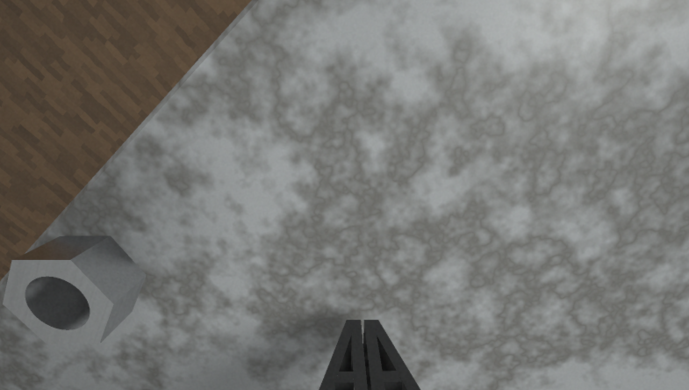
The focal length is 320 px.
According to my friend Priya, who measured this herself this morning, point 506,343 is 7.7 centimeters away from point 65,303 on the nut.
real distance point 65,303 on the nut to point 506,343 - 7.7 centimeters
